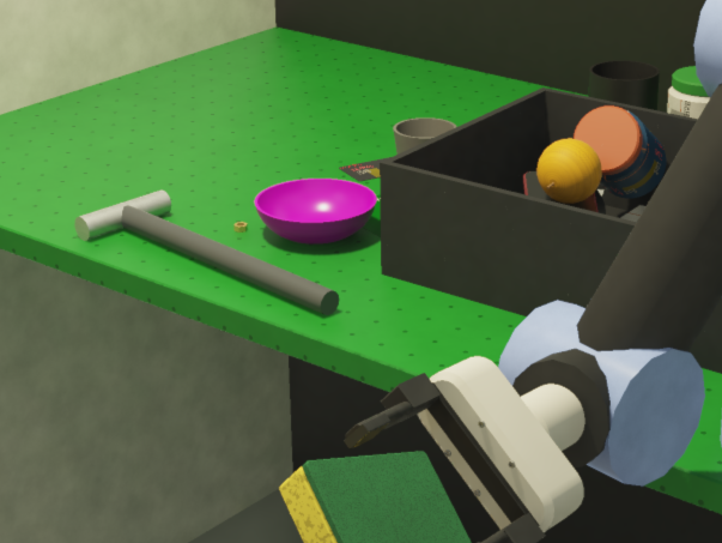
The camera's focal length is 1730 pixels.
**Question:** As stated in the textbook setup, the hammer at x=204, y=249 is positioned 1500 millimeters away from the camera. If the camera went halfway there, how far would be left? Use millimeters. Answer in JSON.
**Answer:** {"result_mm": 750}

